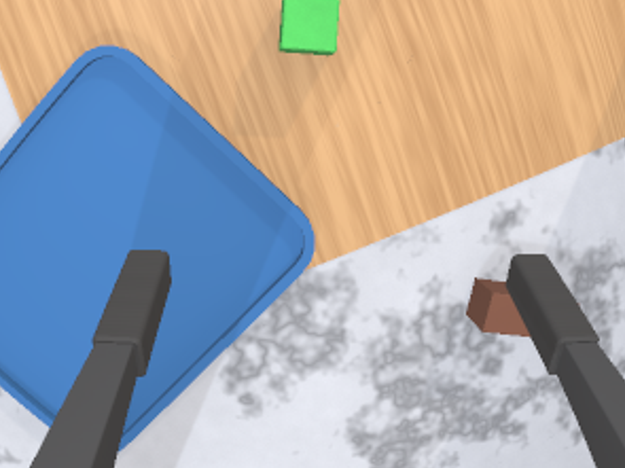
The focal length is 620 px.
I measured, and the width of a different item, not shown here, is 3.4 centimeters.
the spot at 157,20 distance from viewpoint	34.9 centimeters
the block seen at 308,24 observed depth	33 centimeters
